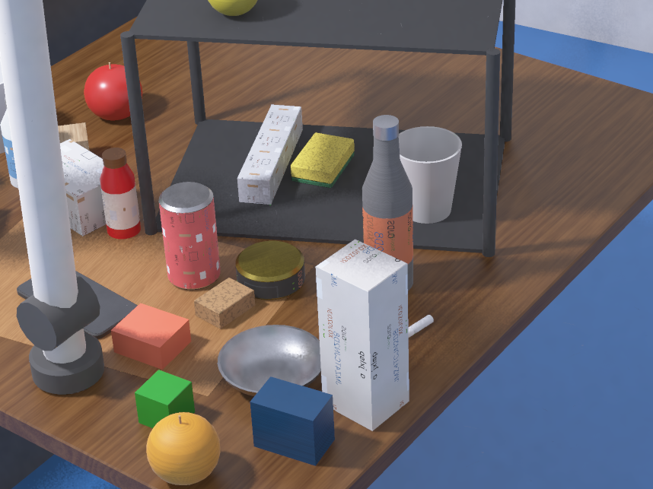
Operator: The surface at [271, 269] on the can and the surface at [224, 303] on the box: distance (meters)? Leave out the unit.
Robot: 0.08
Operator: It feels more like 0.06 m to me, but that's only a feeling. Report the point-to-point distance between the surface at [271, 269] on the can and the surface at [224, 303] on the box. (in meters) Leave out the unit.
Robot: 0.08
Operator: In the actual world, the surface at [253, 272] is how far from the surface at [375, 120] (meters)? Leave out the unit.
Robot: 0.25
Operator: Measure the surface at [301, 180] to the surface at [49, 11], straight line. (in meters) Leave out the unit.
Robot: 0.62
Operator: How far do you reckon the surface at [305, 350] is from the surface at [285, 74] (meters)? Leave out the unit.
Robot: 0.68
